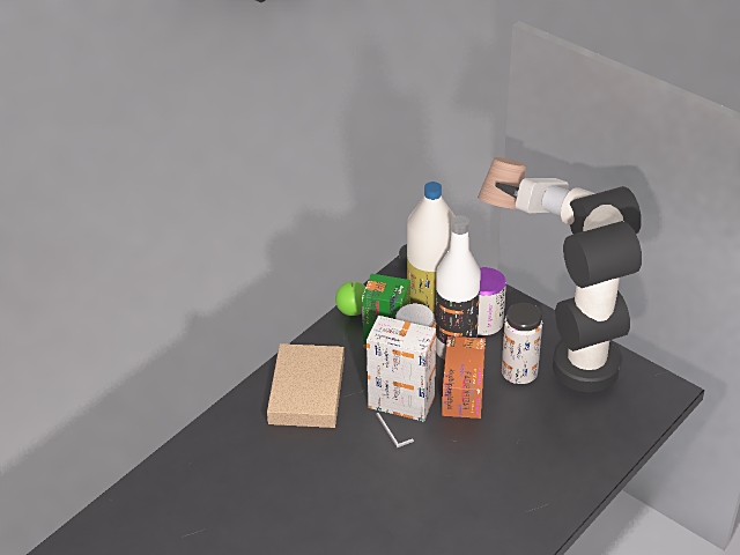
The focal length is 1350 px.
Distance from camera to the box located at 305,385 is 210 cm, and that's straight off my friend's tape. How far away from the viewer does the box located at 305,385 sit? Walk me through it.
Depth = 210.0 cm (your figure)
There's nothing to calculate: the depth is 210.0 cm.
